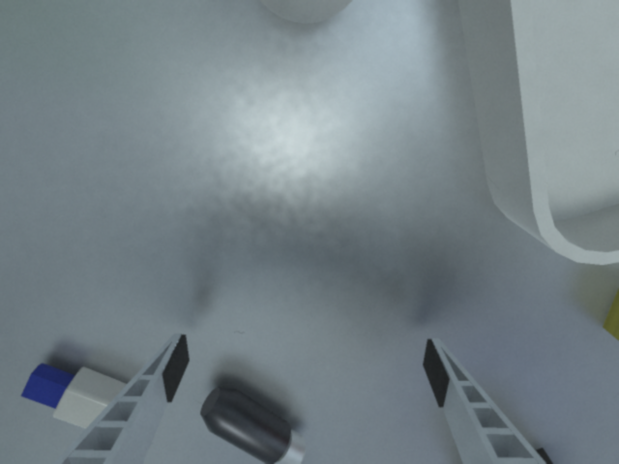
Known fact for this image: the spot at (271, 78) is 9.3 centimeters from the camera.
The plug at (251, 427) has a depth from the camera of 12.6 centimeters.
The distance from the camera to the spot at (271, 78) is 9.3 centimeters.
